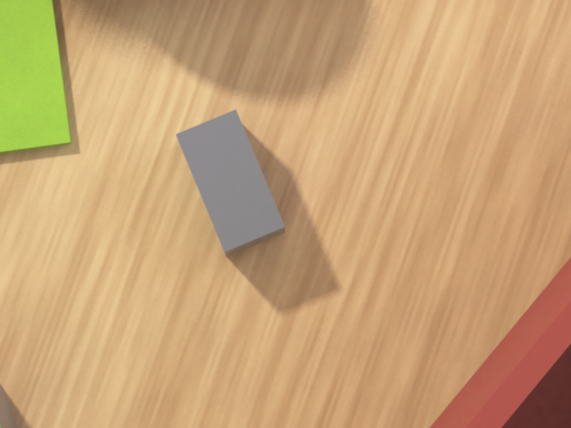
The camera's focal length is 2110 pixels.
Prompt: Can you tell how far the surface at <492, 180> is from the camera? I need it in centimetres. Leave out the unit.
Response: 69.7

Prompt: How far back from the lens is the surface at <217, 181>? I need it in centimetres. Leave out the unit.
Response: 67.3

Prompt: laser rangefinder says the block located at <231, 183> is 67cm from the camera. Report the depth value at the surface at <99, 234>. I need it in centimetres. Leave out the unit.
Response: 69.2

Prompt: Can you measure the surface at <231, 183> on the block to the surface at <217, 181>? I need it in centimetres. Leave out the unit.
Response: 0.4

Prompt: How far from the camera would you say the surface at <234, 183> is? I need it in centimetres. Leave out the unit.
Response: 67

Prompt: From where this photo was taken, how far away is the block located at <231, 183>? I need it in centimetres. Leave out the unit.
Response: 67

